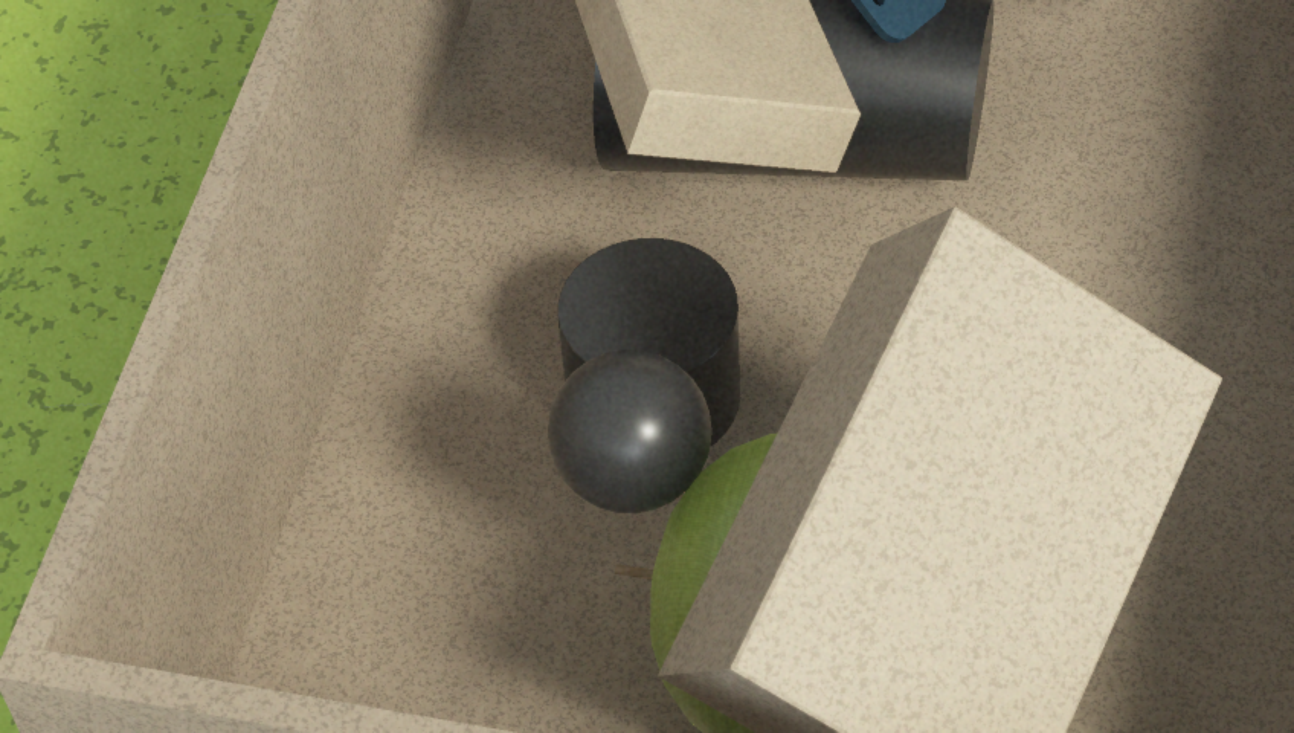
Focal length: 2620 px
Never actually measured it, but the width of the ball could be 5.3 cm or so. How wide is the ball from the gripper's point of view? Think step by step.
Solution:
Depth ≈ 62.8 cm
Edges: (572, 374), (687, 489)
Apparent size = √((687 − 572)² + (489 − 374)²) = 163 px
Actual size = depth × apparent size ÷ focal length = 62.8 × 163 ÷ 2620 = 3.9 cm
